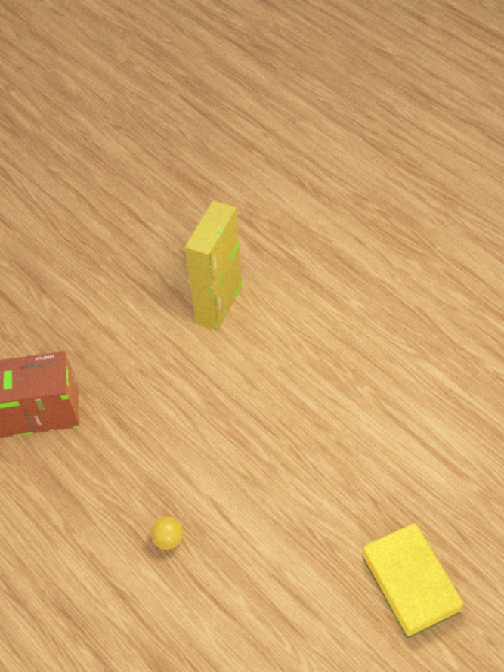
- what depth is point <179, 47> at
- The distance between the lens and point <179, 47> is 1688 mm.
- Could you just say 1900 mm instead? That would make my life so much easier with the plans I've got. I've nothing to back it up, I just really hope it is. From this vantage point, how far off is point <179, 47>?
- Relative to the camera, point <179, 47> sits at a depth of 1688 mm.
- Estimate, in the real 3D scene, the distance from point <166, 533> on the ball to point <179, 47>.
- A string stretched from point <166, 533> on the ball to point <179, 47> would measure 965 mm.
